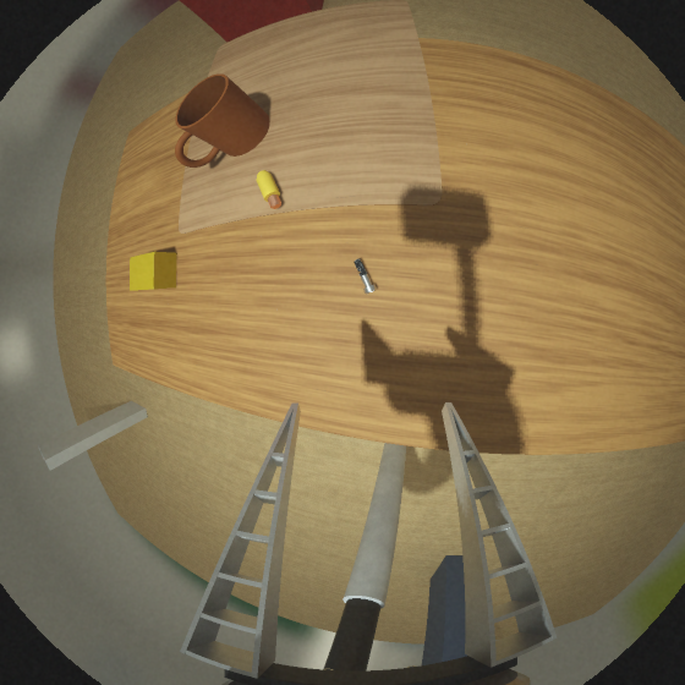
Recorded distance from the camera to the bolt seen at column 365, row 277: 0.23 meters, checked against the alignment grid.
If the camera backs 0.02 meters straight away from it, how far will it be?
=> 0.25 meters
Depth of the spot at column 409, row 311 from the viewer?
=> 0.236 meters
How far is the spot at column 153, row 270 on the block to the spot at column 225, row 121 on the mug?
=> 0.197 meters
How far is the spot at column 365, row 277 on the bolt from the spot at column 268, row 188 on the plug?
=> 0.136 meters
